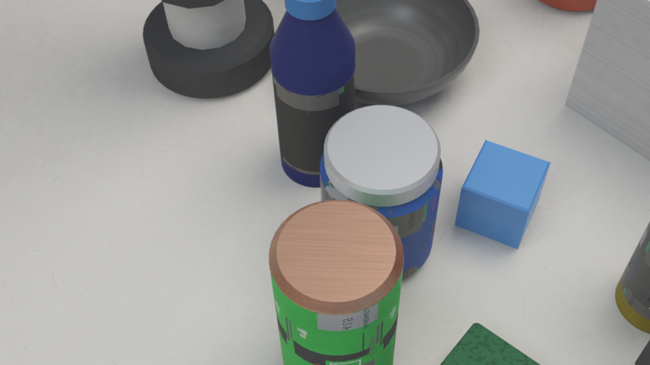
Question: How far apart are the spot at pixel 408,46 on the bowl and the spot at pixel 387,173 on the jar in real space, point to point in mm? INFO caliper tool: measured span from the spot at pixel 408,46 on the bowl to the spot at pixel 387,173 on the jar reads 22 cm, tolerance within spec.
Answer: 220 mm

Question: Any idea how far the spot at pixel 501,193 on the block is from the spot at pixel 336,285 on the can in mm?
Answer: Around 166 mm

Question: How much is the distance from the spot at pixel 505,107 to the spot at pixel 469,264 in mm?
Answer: Around 141 mm

